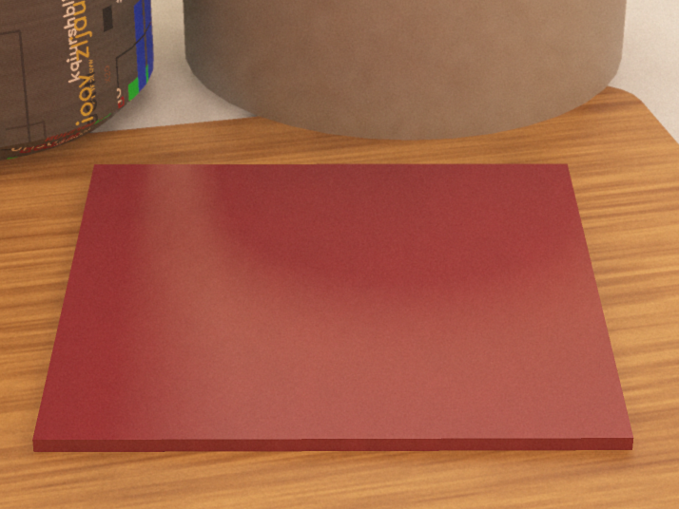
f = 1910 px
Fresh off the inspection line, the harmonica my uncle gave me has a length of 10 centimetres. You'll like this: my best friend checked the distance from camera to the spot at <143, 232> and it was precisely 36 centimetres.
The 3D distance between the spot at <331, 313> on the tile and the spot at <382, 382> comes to 2.3 centimetres.
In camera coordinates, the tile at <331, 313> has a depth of 33.5 centimetres.
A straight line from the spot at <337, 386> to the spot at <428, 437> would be 2.1 centimetres long.
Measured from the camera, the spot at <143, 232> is 36 centimetres away.
